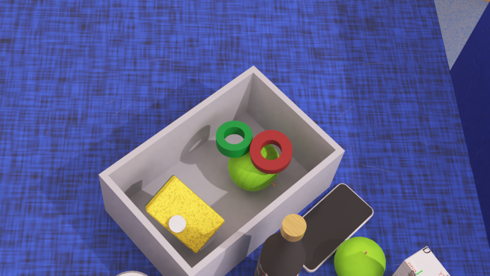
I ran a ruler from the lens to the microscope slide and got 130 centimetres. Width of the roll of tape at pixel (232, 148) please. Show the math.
Depth ≈ 108.6 cm
Edge pixels: (216, 139), (252, 139)
Size in the image = 252 − 216 = 36 px
Focal length ≈ 720 px
Real size = depth × size in the image ÷ focal length = 108.6 × 36 ÷ 720 = 5.4 cm
